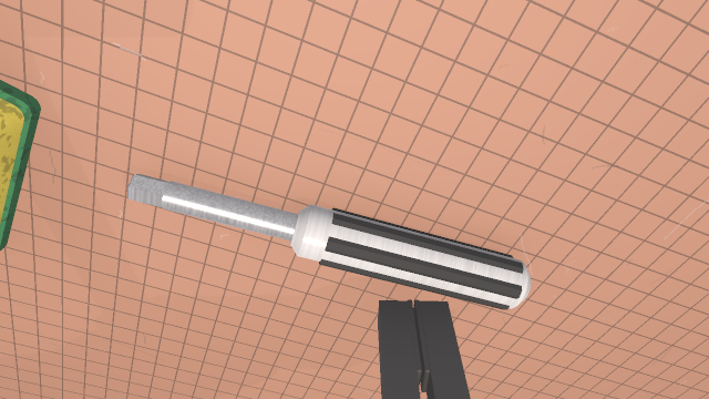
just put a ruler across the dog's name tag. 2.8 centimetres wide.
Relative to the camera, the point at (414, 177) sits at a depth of 13 centimetres.
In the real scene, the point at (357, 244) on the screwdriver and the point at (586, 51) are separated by 8 centimetres, point to point.
